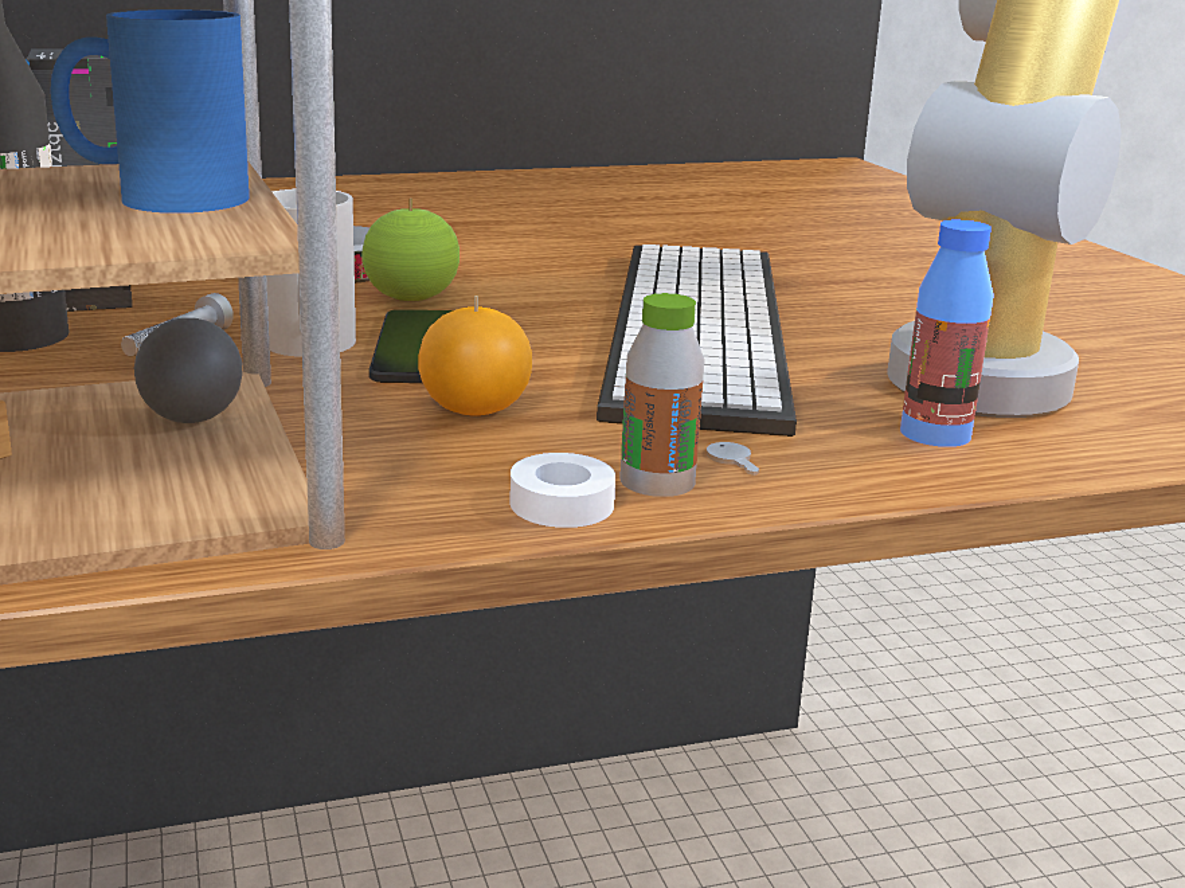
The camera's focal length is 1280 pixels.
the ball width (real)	6.5 centimeters
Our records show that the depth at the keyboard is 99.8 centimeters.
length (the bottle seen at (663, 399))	11.9 centimeters
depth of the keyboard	99.8 centimeters
